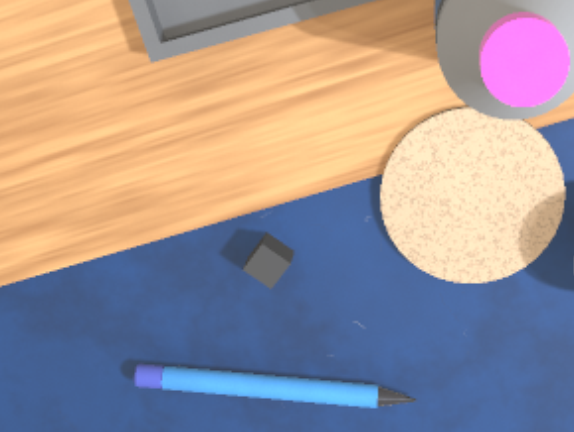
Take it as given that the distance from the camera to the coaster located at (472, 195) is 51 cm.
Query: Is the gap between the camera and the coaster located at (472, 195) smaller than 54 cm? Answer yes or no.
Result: yes
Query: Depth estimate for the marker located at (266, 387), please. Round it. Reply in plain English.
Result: The marker located at (266, 387) has a depth from the camera of 55 cm.
